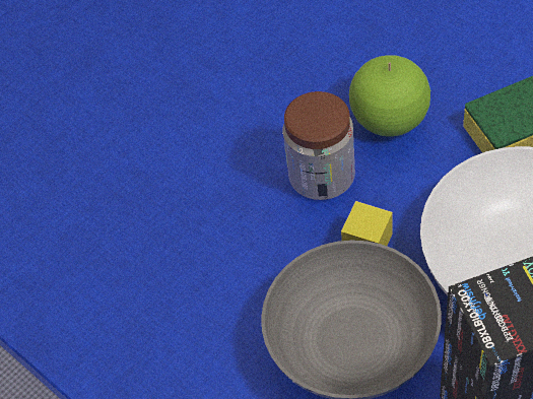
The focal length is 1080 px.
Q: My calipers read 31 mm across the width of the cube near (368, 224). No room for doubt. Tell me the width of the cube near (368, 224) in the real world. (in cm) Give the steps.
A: Actual size ≈ 3.1 cm (as stated)
No estimate is needed, so the answer is 3.1 cm.
